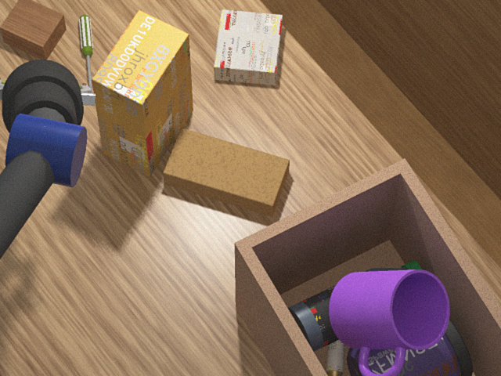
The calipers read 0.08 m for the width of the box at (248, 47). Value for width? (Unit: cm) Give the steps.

Real span ≈ 8.0 cm (from the question)
Answer: 8.0 cm
